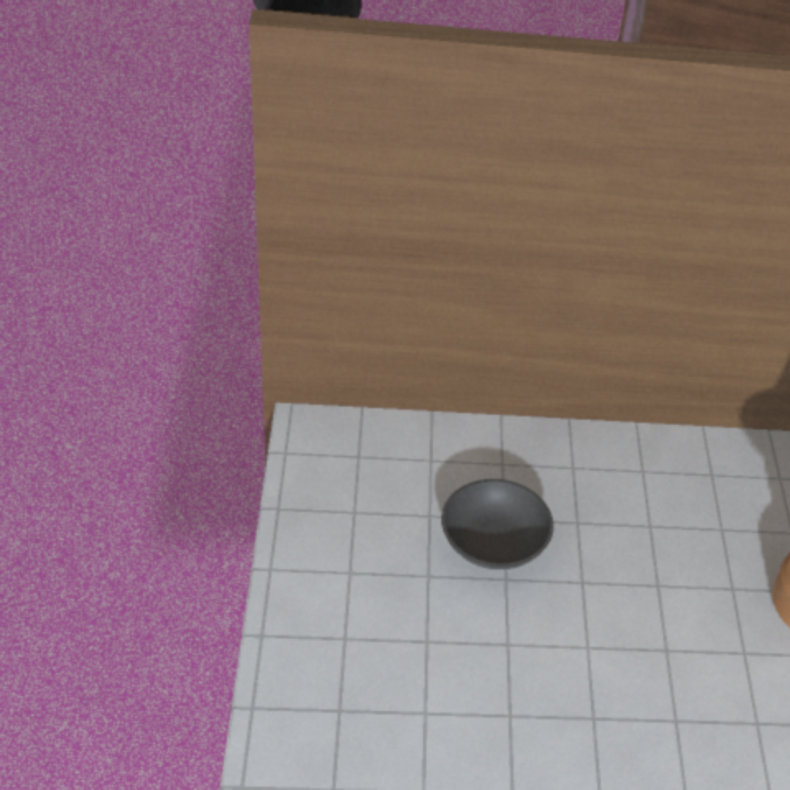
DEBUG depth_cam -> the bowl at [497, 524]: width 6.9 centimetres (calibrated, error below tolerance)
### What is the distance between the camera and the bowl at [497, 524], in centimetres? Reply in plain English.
Along the camera's viewing axis, the bowl at [497, 524] is 81.4 centimetres out.

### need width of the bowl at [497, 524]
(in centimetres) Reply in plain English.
The width of the bowl at [497, 524] is 6.9 centimetres.

